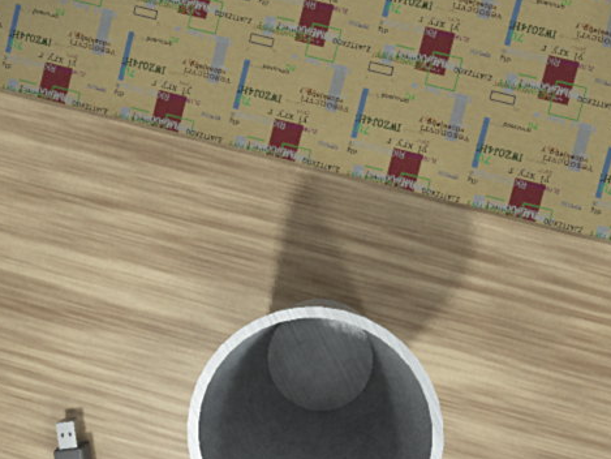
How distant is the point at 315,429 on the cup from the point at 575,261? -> 131 mm
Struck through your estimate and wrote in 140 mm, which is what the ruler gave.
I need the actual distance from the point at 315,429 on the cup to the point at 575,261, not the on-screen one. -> 140 mm
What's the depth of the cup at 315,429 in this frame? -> 282 mm
